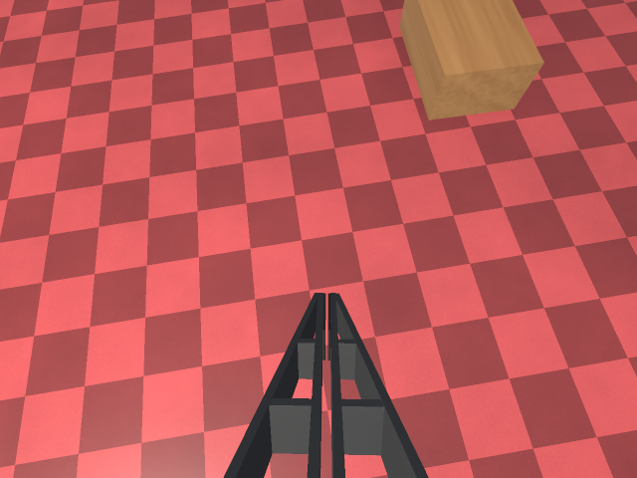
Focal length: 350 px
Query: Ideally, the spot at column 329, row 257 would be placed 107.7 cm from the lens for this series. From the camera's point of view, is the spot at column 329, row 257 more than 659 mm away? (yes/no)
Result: no
